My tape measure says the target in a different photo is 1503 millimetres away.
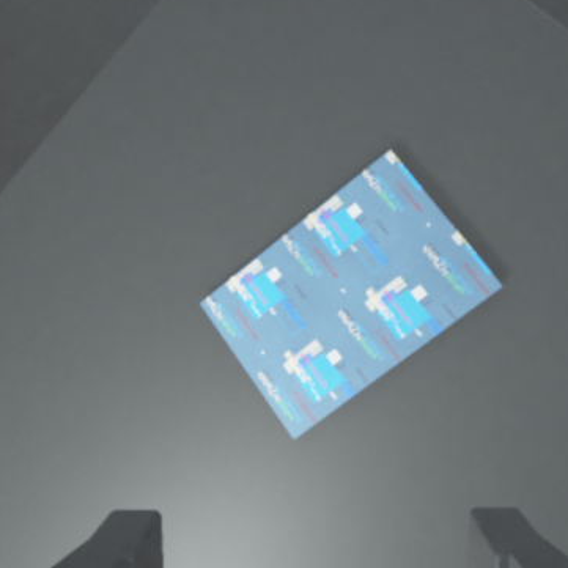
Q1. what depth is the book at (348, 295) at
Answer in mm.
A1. 353 millimetres

